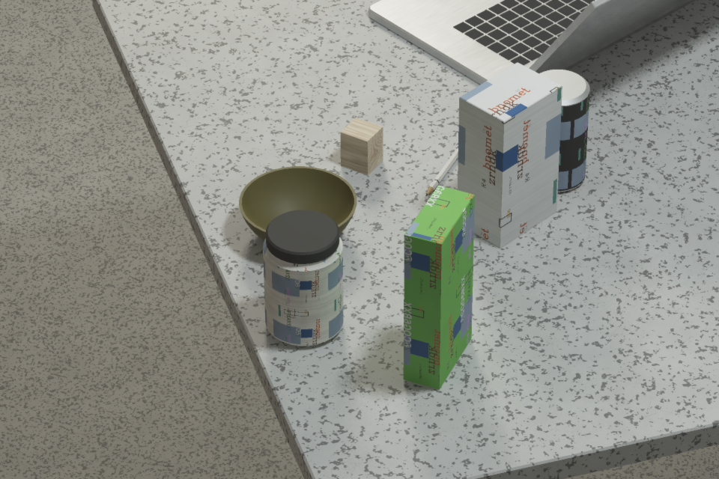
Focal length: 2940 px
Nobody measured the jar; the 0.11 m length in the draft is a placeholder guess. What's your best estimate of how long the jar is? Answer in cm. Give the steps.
Depth ≈ 296.1 cm
Opposite edges: (302, 209), (304, 346)
Apparent size = √((304 − 302)² + (346 − 209)²) = 137 px
True size = depth × apparent size / focal length = 296.1 × 137 / 2940 = 13.8 cm
